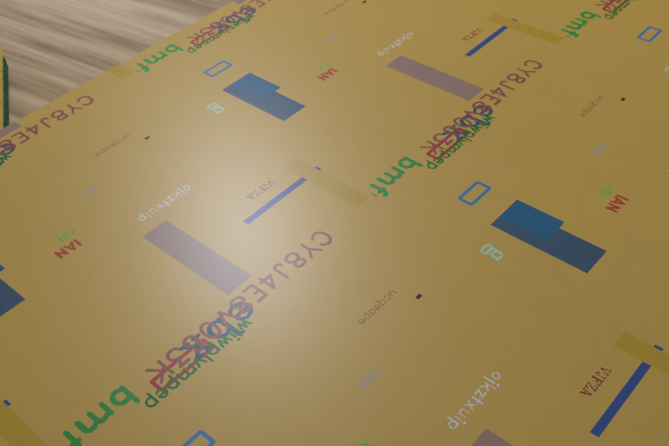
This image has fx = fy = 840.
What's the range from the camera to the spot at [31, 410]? 15.8 centimeters.
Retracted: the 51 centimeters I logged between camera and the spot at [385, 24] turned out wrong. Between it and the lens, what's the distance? 25.4 centimeters.
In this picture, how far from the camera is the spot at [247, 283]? 17.8 centimeters.
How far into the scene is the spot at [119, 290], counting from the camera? 17.9 centimeters.
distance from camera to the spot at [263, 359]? 16.4 centimeters.
